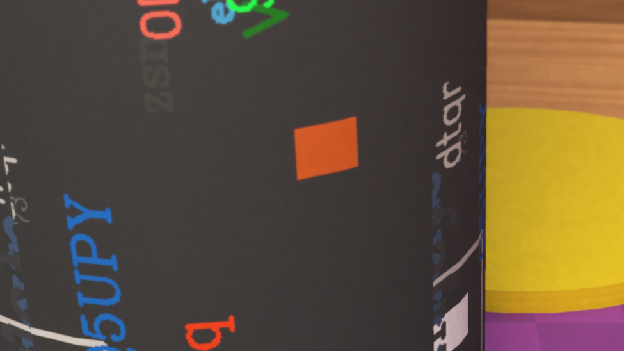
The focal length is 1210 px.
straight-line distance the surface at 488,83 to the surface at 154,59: 20 cm.
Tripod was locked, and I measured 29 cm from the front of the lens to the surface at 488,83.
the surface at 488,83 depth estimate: 29 cm.
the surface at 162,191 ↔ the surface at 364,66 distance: 2 cm.
